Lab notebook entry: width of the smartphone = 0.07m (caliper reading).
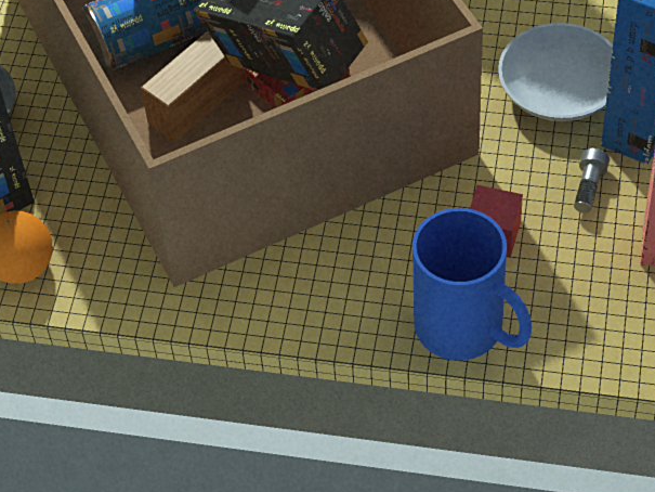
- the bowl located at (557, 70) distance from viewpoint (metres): 1.69
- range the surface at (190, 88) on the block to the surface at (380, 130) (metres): 0.19
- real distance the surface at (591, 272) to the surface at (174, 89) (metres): 0.4
